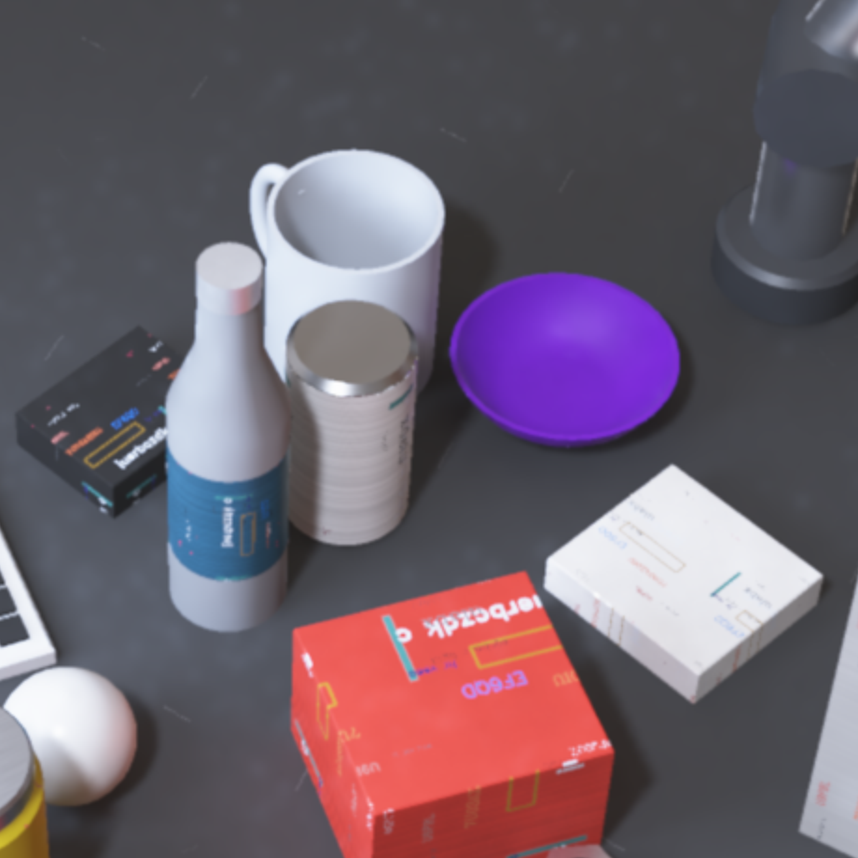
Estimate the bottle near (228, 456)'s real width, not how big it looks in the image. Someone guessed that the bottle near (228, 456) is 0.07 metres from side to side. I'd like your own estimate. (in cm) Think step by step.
Distance from the camera ≈ 158.3 cm
Edges: (166, 437), (290, 437)
Size in pixels = 290 − 166 = 124 px
Focal length ≈ 3300 px
Actual size = distance from the camera × size in pixels ÷ focal length = 158.3 × 124 ÷ 3300 = 5.9 cm
